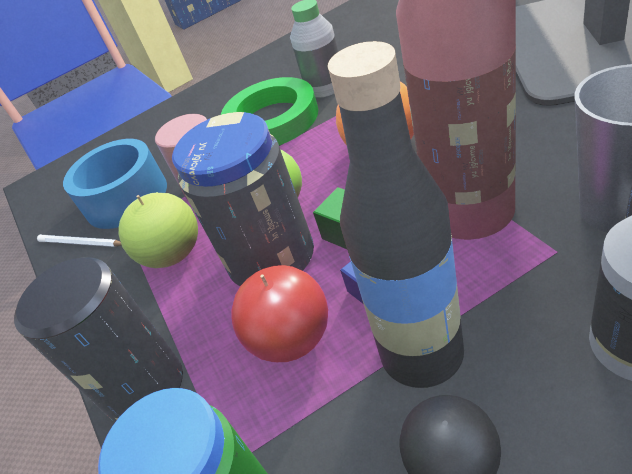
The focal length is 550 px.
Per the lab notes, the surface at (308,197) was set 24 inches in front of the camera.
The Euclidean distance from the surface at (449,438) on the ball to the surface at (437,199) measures 6 inches.
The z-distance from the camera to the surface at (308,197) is 24 inches.
